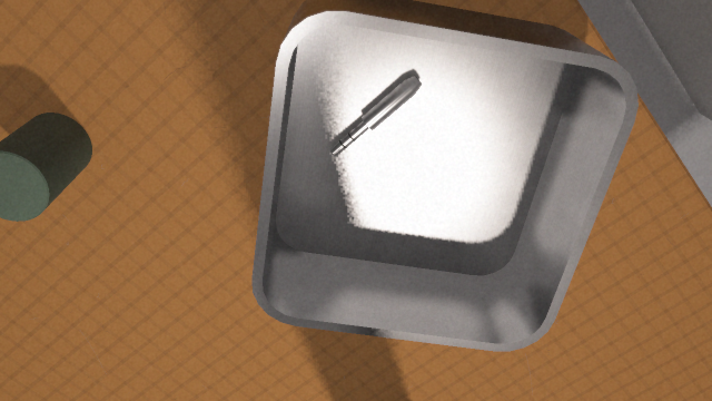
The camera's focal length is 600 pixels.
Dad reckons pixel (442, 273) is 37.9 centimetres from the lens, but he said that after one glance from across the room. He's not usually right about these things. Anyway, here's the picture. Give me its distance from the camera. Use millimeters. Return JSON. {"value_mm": 430}
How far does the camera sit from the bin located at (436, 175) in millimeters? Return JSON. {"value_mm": 398}
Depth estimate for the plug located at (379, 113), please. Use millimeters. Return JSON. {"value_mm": 367}
